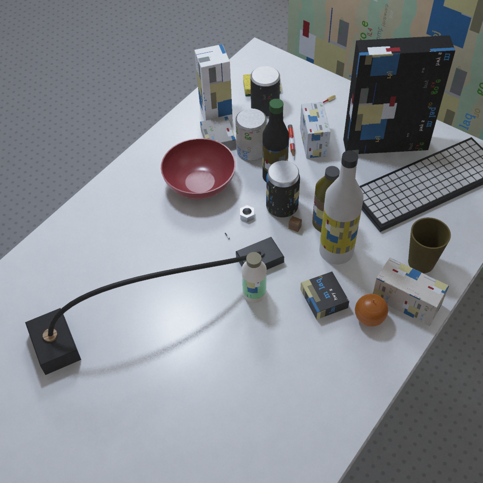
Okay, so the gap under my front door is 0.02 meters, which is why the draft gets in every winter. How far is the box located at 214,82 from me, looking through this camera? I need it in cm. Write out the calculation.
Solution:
Actual size ≈ 8.2 cm
Endpoints: (197, 85), (230, 82)
Apparent size = √((230 − 197)² + (85 − 82)²) = 33 px
Focal length ≈ 700 px
Distance = focal length × actual size ÷ apparent size = 700 × 8.2 ÷ 33 = 173.9 cm
